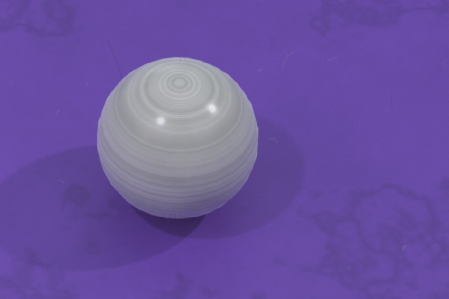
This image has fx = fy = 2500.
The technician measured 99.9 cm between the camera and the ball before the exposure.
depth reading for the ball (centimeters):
99.9
